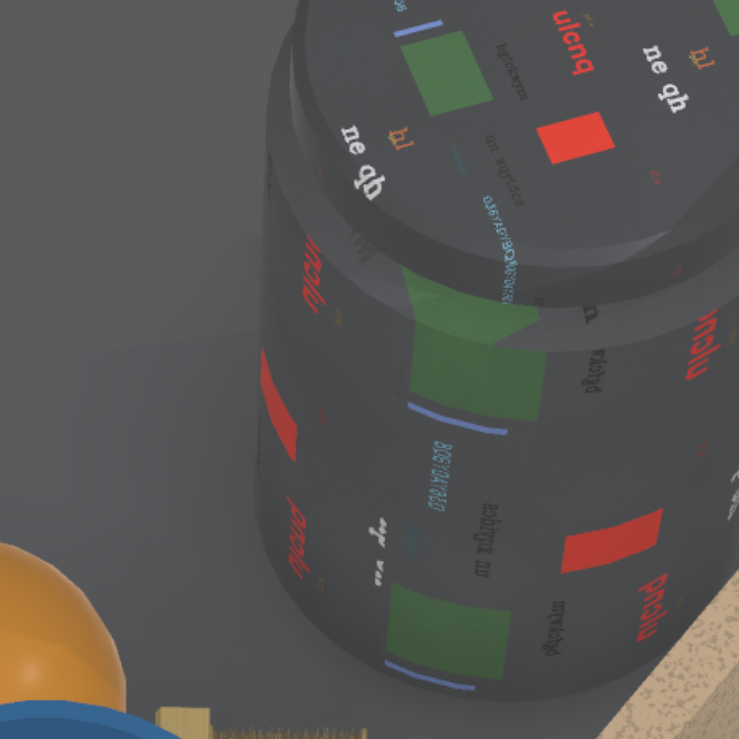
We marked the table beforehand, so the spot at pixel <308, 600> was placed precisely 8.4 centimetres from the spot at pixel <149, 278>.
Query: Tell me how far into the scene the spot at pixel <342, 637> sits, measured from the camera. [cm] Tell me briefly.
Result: 80.4 centimetres from the camera.
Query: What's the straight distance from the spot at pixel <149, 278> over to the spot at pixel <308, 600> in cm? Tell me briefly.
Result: It comes to 8.4 centimetres.
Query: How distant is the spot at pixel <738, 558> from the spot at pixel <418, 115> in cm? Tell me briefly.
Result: 15.4 centimetres
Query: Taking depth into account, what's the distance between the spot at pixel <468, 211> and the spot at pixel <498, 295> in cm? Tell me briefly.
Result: 1.5 centimetres
